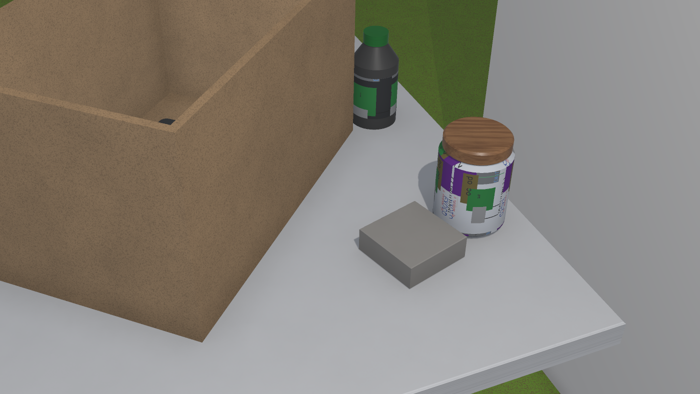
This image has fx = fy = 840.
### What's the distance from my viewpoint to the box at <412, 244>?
81.2cm.

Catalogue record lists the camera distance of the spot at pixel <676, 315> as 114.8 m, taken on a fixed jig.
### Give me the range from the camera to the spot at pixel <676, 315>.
114.8 m can't be right. It looks like about 114.8cm.

